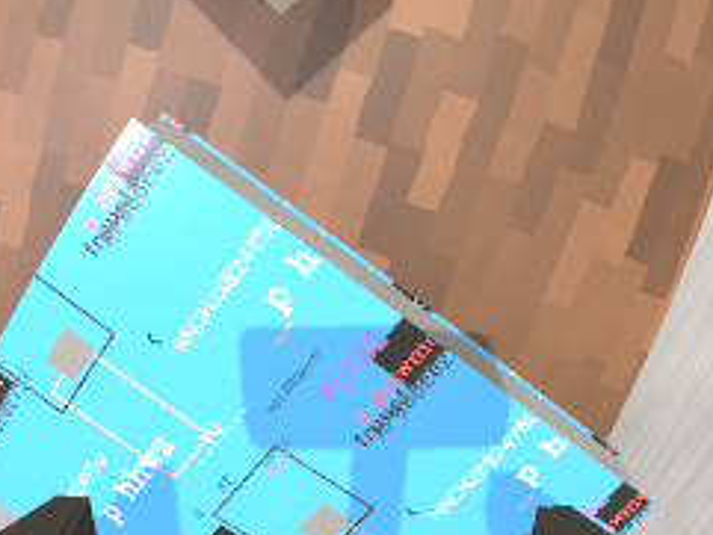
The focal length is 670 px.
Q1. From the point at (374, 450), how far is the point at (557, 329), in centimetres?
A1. 7.7 cm.

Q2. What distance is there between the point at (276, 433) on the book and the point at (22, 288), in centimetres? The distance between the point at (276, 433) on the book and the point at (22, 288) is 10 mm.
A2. That 10 mm doesn't fit this picture. I'd estimate 10.5 cm.

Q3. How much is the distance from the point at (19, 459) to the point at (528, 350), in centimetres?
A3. 17.7 cm.

